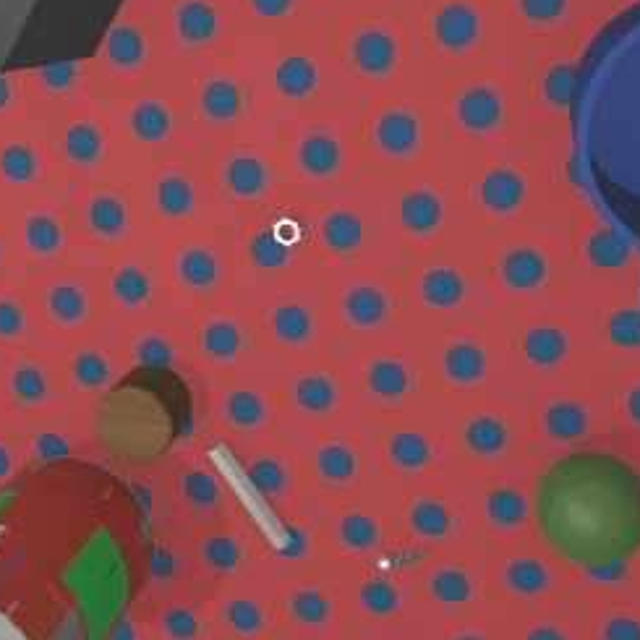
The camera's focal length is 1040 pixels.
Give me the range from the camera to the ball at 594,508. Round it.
37 cm

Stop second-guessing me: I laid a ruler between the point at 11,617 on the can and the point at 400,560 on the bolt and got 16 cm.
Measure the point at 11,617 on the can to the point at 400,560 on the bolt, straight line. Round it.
16 cm

